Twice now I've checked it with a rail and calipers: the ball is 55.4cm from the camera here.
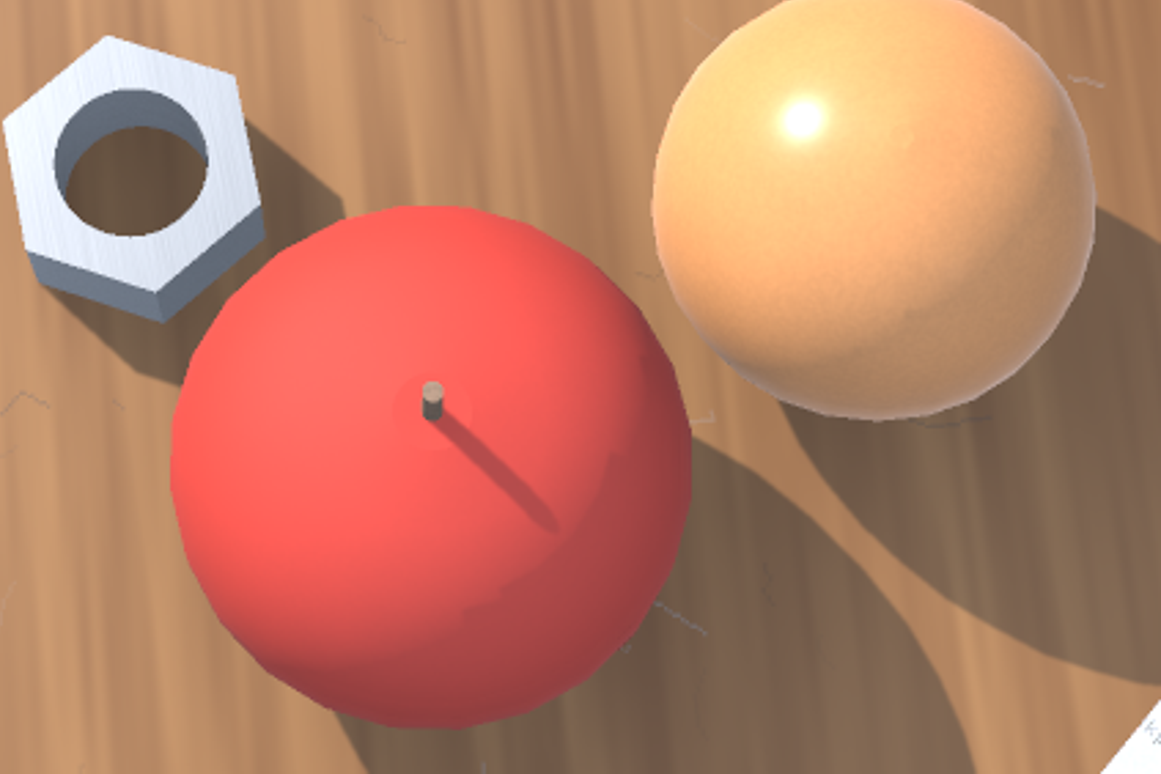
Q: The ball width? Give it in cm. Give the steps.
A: Distance = 55.4 cm (given)
Opposite edges: (719, 45), (1030, 356)
Size in pixels = √((1030 - 719)² + (356 - 45)²) = 440 px
Focal length ≈ 3480 px
Real size = distance × size in pixels / focal length = 55.4 × 440 / 3480 = 7.0 cm
